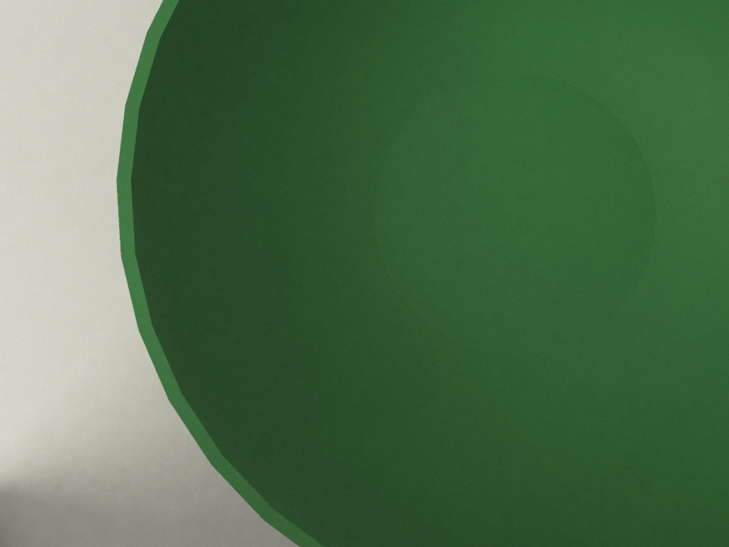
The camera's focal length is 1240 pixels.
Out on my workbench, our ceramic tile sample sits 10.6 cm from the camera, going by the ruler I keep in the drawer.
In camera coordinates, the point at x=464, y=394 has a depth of 31.5 cm.
